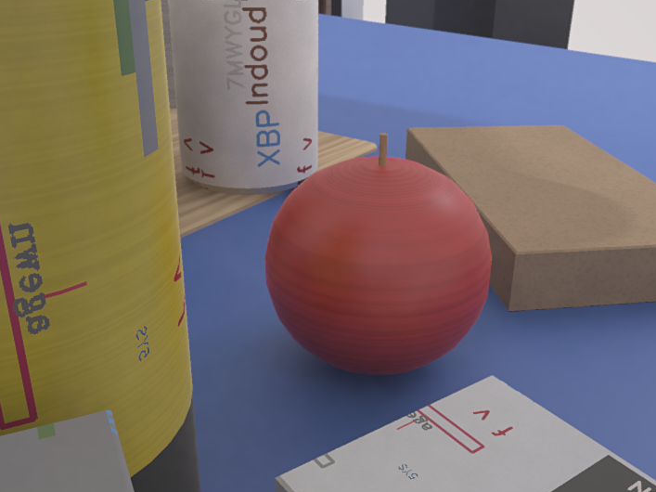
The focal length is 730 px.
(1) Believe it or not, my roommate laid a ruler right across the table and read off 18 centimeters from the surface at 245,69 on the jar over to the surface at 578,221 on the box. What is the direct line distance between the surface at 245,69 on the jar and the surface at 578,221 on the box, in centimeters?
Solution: 18 centimeters, going by the figure you gave.
